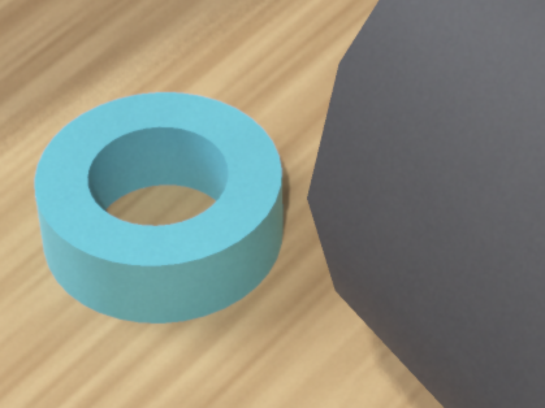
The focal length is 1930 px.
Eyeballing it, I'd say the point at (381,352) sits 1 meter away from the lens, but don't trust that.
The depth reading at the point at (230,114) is 0.45 meters.
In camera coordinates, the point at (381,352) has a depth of 0.42 meters.
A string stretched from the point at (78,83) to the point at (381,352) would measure 0.12 meters.
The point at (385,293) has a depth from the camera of 0.27 meters.
